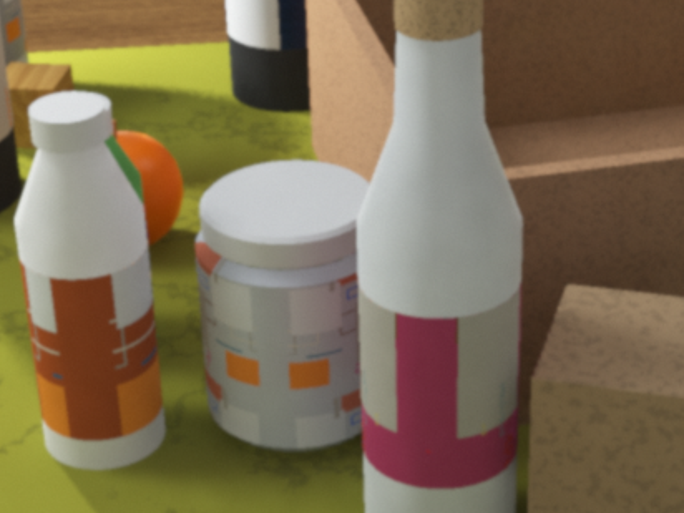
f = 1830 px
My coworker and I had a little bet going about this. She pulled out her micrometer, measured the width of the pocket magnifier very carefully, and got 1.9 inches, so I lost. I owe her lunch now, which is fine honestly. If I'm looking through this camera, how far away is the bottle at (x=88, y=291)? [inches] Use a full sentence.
Seen from the camera, the bottle at (x=88, y=291) lies at a depth of 28.8 inches.

